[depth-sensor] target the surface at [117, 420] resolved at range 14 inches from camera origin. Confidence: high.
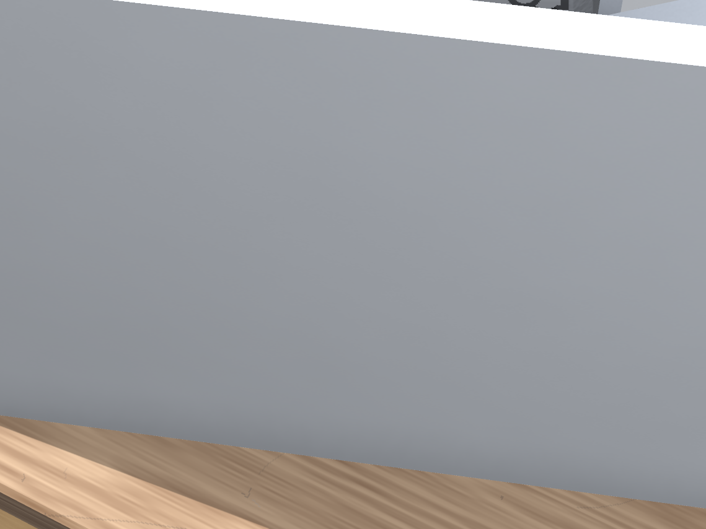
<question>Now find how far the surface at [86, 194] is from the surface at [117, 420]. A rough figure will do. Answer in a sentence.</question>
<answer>A string stretched from the surface at [117, 420] to the surface at [86, 194] would measure 4 inches.</answer>
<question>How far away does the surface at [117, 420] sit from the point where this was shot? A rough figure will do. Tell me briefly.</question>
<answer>The depth of the surface at [117, 420] is 14 inches.</answer>
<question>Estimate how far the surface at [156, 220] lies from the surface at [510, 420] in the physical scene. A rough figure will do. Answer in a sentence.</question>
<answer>A straight line from the surface at [510, 420] to the surface at [156, 220] would be 4 inches long.</answer>
